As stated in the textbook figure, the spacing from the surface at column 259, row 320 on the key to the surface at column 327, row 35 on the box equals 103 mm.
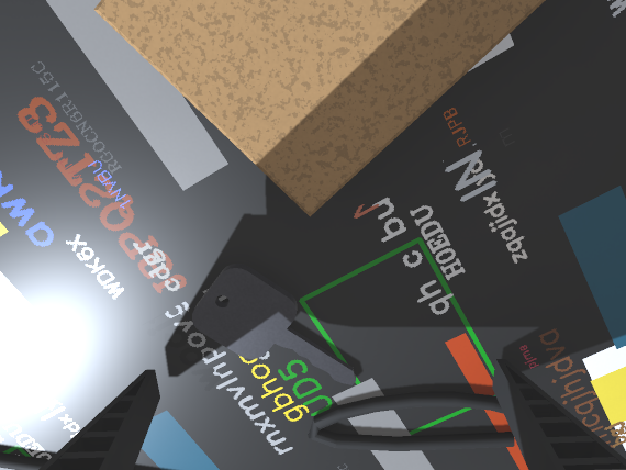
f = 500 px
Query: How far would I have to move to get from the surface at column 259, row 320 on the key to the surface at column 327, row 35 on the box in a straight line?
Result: I get 103 mm.
